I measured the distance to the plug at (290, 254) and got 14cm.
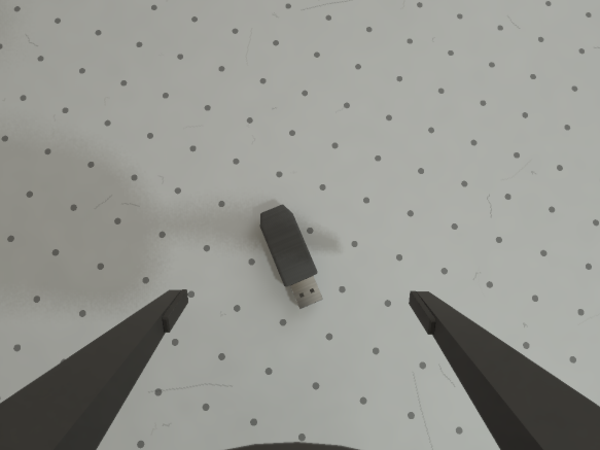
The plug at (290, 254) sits 14cm from the camera.
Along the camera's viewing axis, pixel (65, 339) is 13.8cm out.
